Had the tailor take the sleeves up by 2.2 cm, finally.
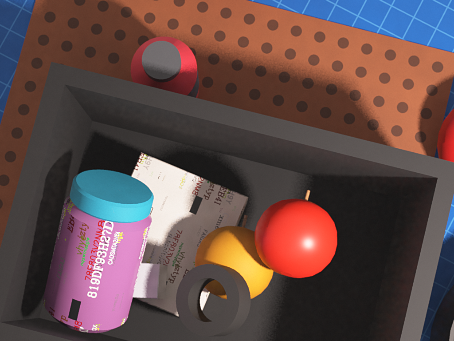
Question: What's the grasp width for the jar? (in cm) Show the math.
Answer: Distance from the camera: about 81.9 cm
Edges: (56, 241), (141, 262)
Apparent size = sqrt((141 - 56)^2 + (262 - 241)^2) = 88 px
Focal length: about 1130 px
Real size = distance from the camera * apparent size / focal length = 81.9 * 88 / 1130 = 6.4 cm
